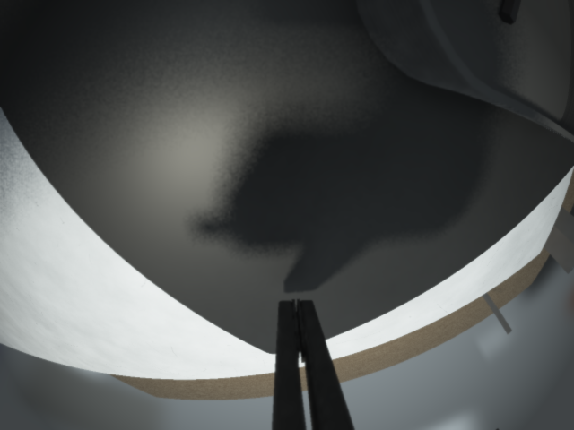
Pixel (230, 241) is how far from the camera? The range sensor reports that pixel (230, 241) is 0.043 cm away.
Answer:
Roughly 10.3 cm. The 0.043 cm figure must have the wrong number or unit.
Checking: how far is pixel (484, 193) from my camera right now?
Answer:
10.6 cm
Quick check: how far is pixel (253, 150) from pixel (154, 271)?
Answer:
8.5 cm
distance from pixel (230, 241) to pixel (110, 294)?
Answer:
10.3 cm
